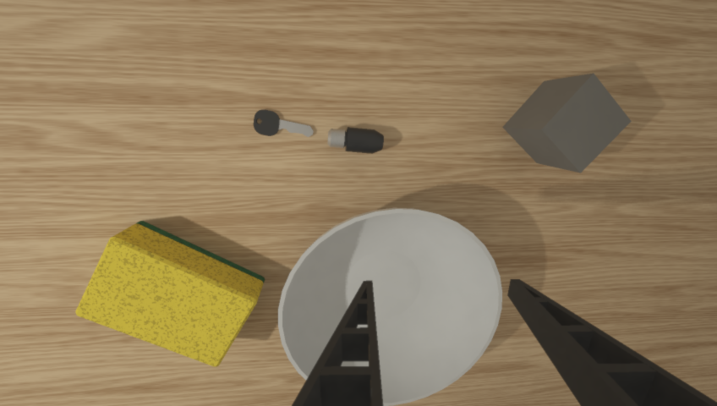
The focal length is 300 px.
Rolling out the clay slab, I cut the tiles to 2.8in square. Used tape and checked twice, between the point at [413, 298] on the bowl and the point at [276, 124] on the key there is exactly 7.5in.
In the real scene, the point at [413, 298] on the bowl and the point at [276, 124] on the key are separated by 7.5in, point to point.
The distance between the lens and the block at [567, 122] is 8in.
